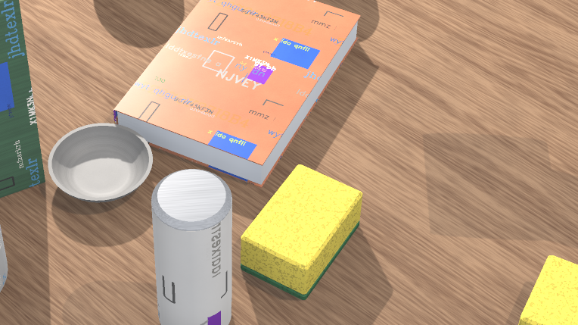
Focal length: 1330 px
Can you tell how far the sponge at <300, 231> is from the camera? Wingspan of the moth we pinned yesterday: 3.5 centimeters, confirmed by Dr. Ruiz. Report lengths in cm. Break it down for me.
Actual span ≈ 6.5 cm
Opposite edges: (265, 205), (336, 255)
Span in the image = √((336 - 265)² + (255 - 205)²) = 87 px
Depth = focal length × actual span / span in the image = 1330 × 6.5 / 87 = 99.4 cm
